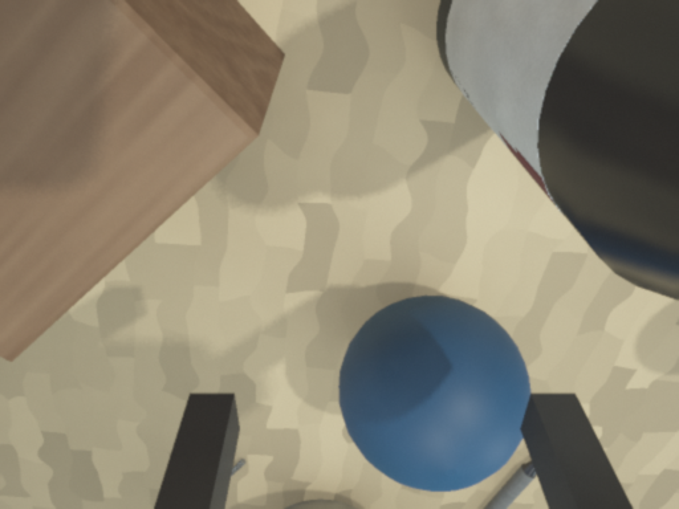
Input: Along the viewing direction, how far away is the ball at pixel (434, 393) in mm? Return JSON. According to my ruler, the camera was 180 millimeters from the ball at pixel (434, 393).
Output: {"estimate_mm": 180}
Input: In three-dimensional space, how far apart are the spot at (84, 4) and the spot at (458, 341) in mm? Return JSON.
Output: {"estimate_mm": 151}
